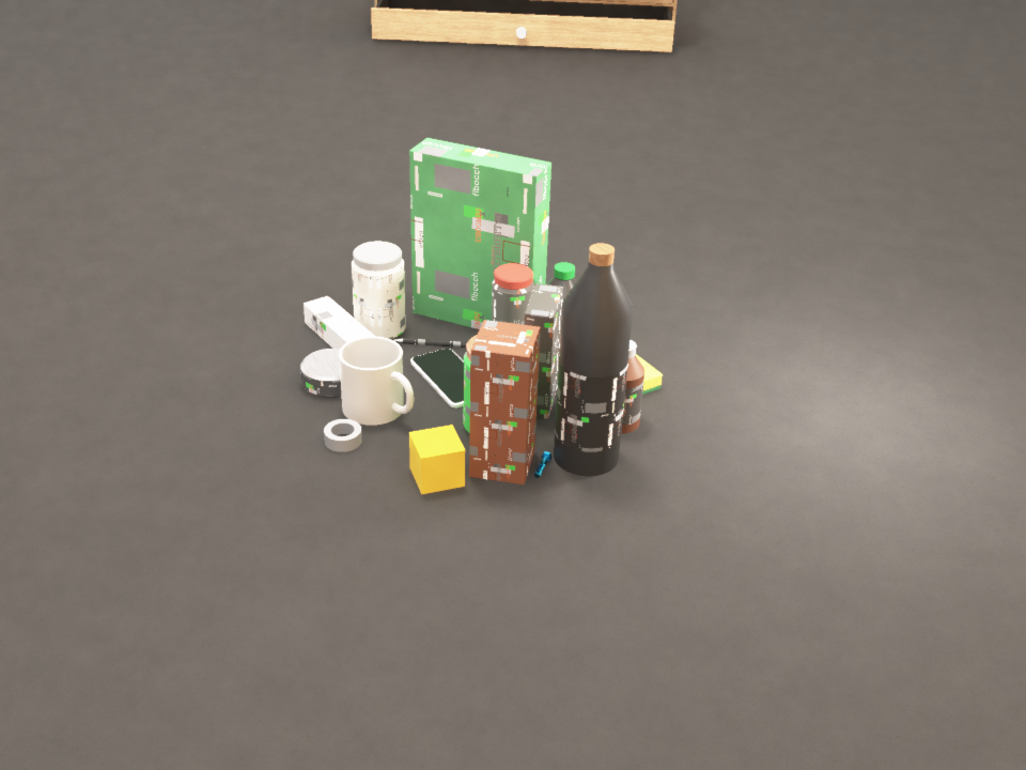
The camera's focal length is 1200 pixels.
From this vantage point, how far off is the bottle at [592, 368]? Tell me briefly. The bottle at [592, 368] sits 148 cm from the camera.
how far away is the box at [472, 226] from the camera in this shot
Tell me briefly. The scene depth at the box at [472, 226] is 179 cm.
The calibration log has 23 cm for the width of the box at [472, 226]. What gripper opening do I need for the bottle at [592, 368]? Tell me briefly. In reality, the bottle at [592, 368] is 9 cm wide.
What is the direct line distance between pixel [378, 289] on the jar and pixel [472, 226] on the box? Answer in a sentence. The distance from pixel [378, 289] on the jar to pixel [472, 226] on the box is 18 cm.
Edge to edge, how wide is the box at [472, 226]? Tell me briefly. Measured across, the box at [472, 226] comes to 23 cm.
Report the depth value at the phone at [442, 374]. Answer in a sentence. The z-distance from the camera to the phone at [442, 374] is 189 cm.
